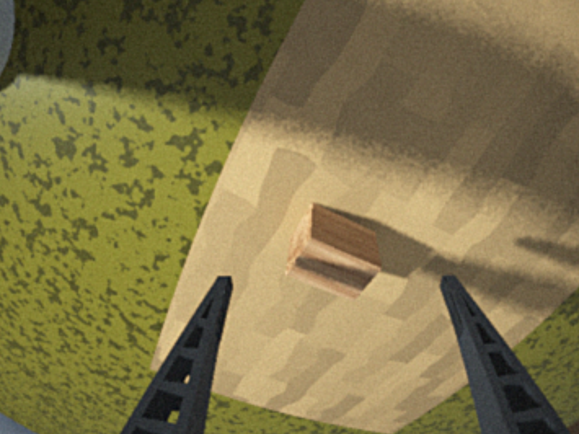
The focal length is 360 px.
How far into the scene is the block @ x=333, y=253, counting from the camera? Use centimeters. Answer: 16.9
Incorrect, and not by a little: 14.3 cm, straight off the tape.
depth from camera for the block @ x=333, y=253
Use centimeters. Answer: 14.3
